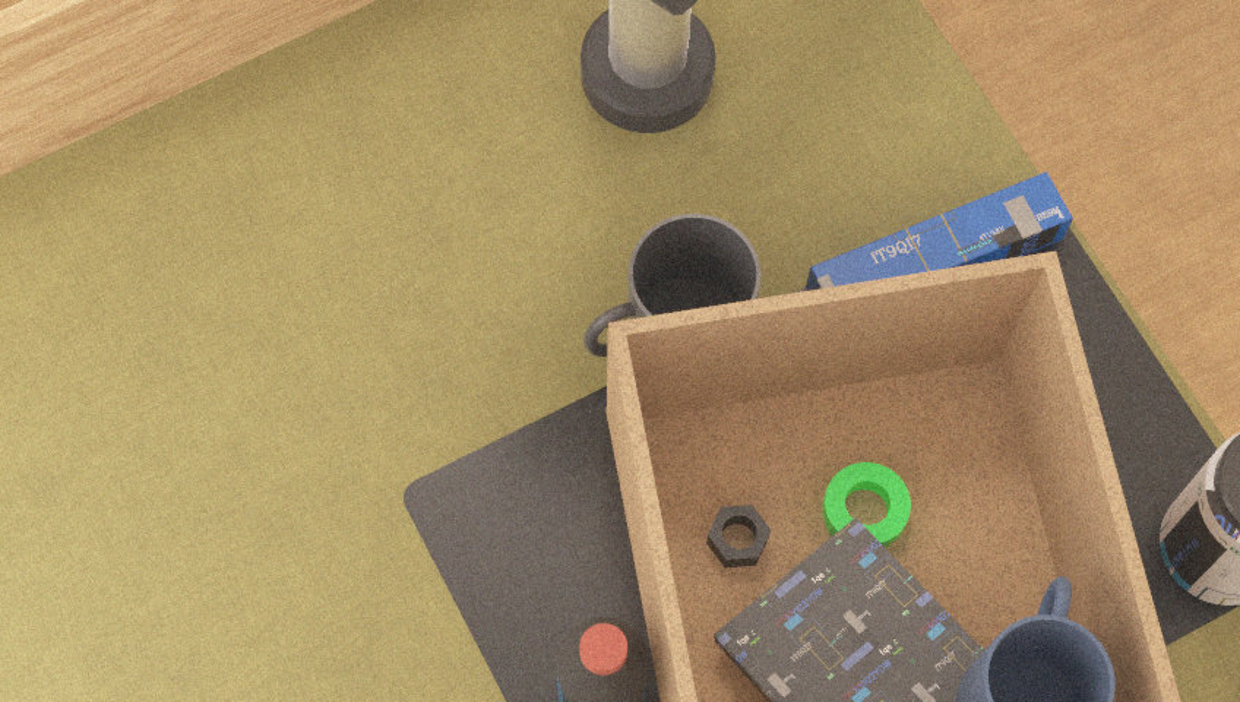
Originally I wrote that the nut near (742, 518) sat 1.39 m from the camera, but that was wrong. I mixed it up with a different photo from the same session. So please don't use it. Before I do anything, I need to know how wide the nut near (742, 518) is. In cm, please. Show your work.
Depth ~ 149.8 cm
Edges: (712, 524), (764, 548)
Apparent span = sqrt((764 - 712)**2 + (548 - 524)**2) = 57 px
Focal length ~ 2150 px
True span = depth * apparent span / focal length = 149.8 * 57 / 2150 = 4.0 cm
